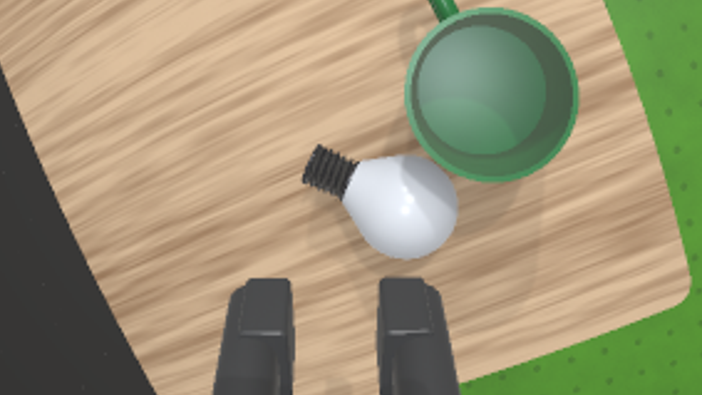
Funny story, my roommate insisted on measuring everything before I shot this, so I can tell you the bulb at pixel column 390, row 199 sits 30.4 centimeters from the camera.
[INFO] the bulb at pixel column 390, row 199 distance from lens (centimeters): 30.4
